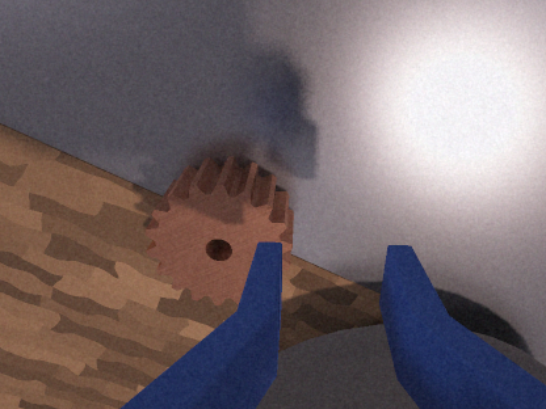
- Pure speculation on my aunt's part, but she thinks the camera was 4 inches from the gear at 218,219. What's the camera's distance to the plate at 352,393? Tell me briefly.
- Maybe 8 inches.
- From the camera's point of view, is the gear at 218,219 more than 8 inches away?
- no
